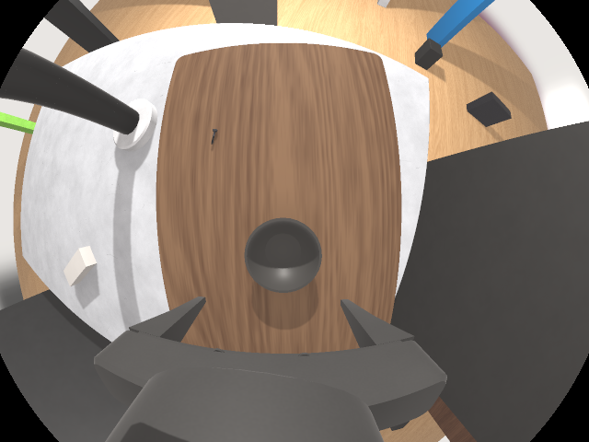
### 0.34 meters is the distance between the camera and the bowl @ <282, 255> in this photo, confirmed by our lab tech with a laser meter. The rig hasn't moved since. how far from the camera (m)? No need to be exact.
0.34 meters.

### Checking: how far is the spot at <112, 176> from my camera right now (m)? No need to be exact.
About 0.31 meters.

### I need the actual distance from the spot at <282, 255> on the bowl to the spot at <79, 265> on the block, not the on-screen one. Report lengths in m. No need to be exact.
About 0.52 meters.

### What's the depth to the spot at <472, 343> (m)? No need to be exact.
About 0.38 meters.

